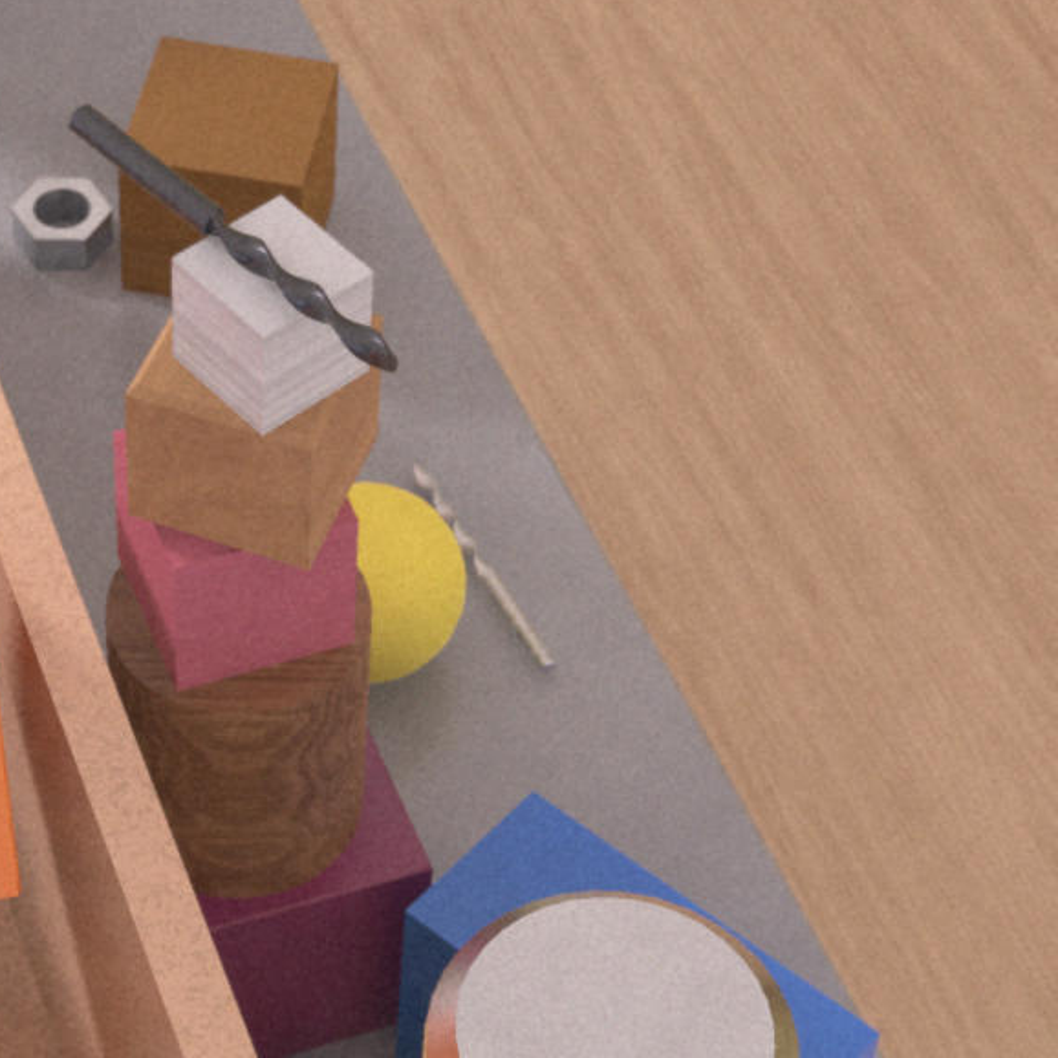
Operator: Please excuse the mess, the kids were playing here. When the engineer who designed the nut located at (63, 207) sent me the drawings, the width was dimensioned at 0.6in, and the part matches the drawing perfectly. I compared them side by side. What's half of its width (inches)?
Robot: 0.3in
